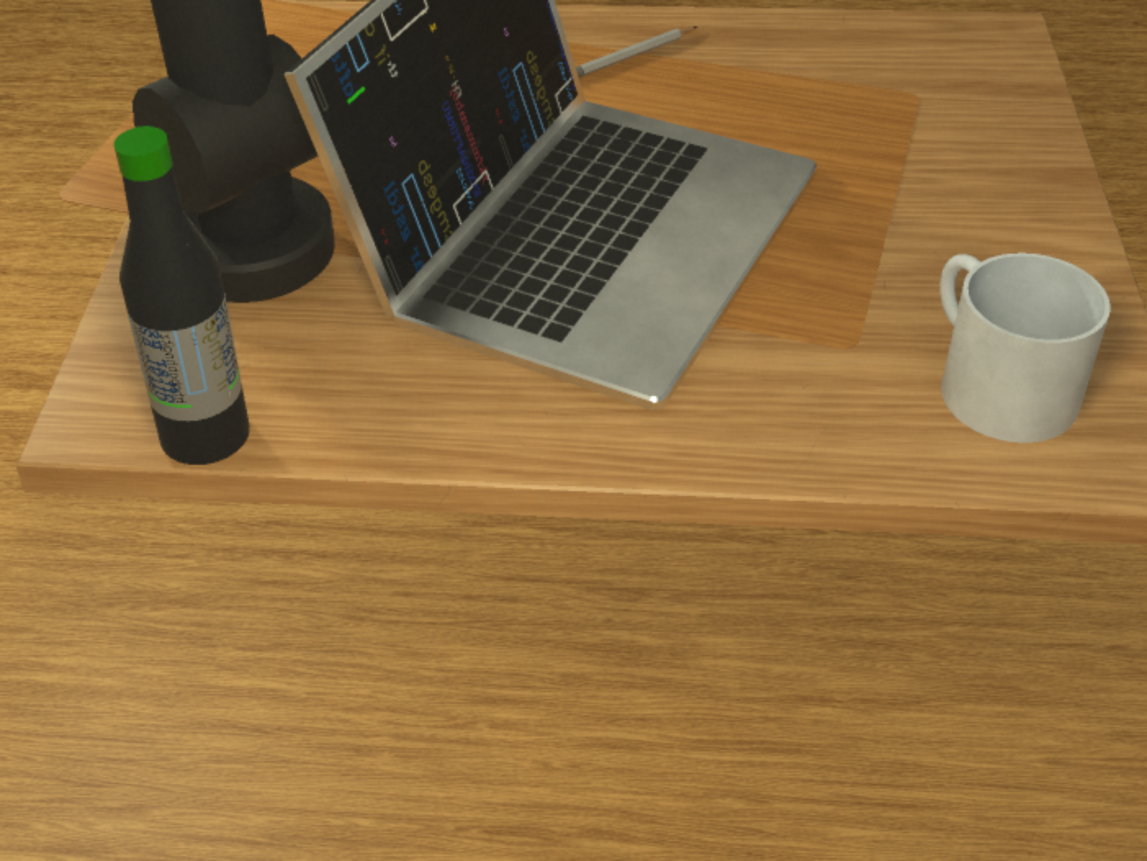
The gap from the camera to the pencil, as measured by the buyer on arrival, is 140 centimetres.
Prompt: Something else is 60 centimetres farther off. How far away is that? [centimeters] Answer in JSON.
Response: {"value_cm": 200}

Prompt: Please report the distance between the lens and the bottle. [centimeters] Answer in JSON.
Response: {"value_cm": 94.6}

